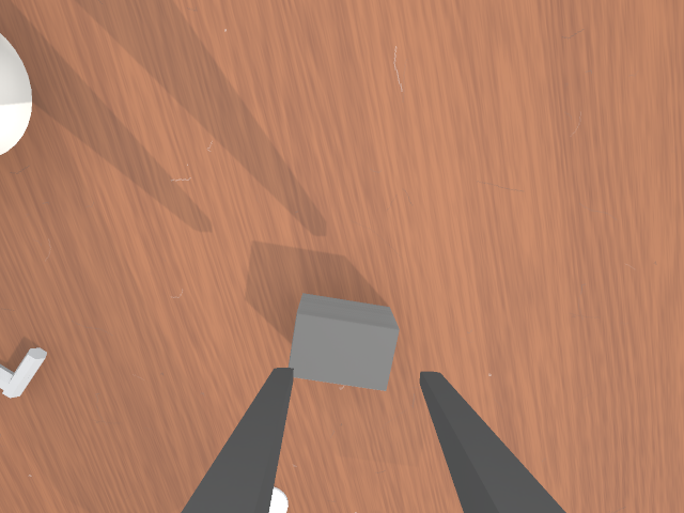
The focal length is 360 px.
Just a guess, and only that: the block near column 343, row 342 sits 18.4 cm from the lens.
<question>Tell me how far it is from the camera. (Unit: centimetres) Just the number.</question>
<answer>15.2</answer>
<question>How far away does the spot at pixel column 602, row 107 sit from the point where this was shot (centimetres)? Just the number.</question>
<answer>16.3</answer>
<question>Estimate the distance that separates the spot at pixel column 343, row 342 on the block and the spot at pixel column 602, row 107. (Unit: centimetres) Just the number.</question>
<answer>15.6</answer>
